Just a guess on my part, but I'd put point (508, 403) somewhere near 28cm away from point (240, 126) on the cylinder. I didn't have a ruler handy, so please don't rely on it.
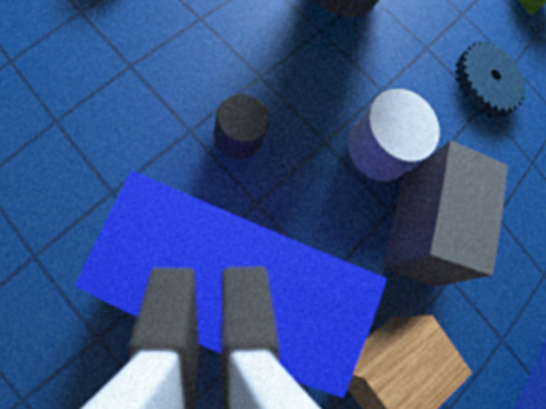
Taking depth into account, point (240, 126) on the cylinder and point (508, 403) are 20.6cm apart.
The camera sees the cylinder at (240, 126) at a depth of 20.5cm.
